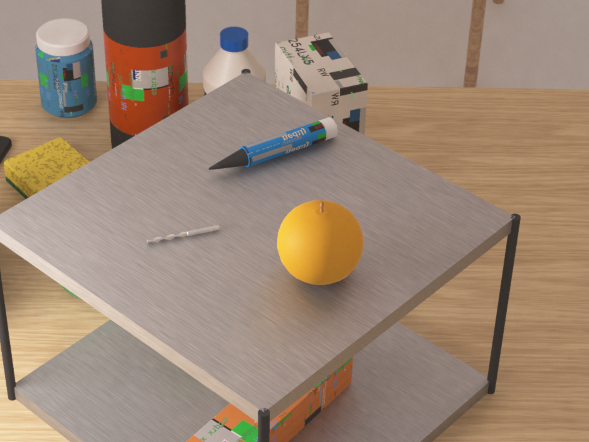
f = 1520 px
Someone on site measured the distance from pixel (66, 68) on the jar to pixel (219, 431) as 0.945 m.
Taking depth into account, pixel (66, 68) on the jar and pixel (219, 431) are 0.945 m apart.
